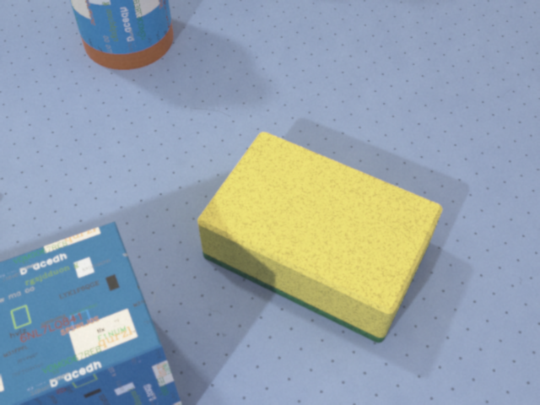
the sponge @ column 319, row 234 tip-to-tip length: 4.4 inches.
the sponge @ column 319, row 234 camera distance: 13.6 inches.
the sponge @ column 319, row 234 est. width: 3.1 inches.
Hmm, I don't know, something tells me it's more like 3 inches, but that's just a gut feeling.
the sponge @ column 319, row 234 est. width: 3.1 inches.
